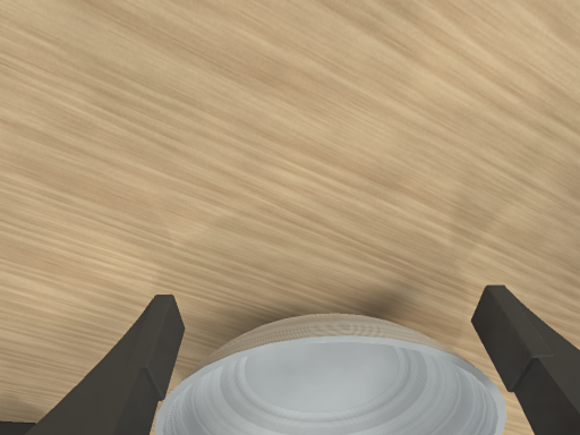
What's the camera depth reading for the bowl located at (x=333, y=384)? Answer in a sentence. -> Its depth is about 17 centimetres.
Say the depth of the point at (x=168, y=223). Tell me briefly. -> Somewhere near 12.1 centimetres.
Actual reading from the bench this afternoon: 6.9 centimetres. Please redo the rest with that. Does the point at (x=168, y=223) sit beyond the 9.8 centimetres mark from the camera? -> No
